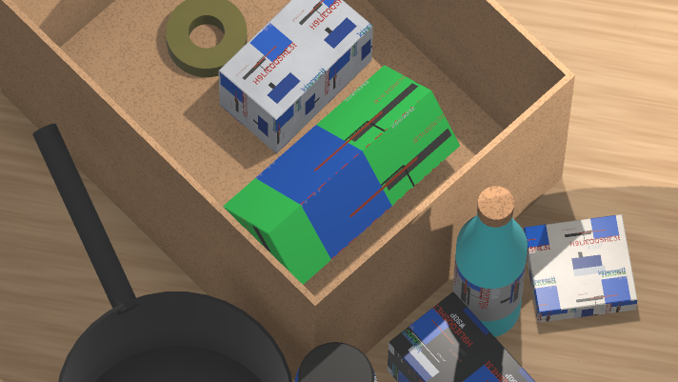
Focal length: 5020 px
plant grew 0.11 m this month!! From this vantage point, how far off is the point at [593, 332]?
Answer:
4.34 m
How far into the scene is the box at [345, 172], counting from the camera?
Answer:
4.29 m
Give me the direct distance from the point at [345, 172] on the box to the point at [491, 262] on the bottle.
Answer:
0.17 m
